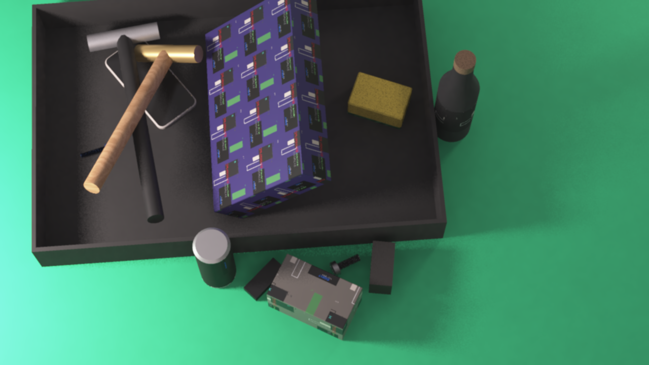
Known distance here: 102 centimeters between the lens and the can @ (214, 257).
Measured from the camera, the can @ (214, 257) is 102 centimeters away.
